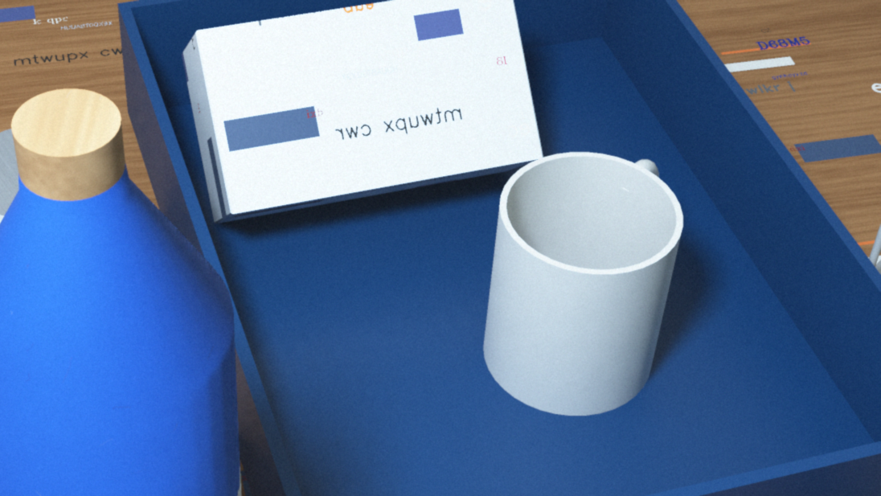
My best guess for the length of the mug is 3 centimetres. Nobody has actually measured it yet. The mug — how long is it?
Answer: 12.6 centimetres.
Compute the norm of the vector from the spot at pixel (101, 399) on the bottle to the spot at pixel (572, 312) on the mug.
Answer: 31.8 centimetres.
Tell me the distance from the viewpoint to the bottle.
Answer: 47.9 centimetres.
